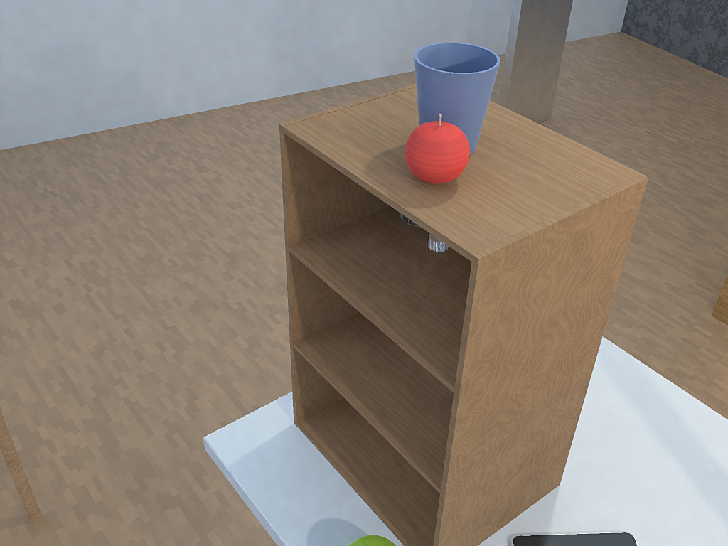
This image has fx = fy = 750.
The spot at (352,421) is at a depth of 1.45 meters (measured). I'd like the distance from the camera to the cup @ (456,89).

It's 0.932 meters away.

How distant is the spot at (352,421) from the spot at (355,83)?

It comes to 3.902 meters.

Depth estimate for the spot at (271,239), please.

3.521 meters.

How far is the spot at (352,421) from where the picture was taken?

From what you told me, 1.45 meters.

